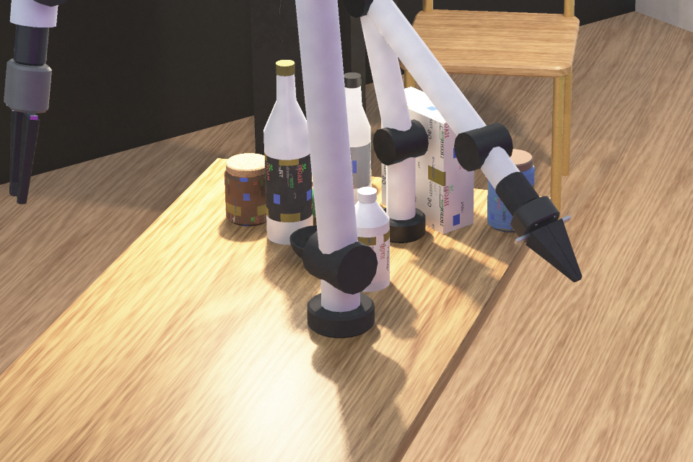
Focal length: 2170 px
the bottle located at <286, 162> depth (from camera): 3.47 meters
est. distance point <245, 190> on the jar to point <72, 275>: 1.96 meters
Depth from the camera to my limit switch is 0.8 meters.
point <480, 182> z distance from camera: 5.95 meters
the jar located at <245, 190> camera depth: 3.57 meters
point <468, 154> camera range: 3.29 meters
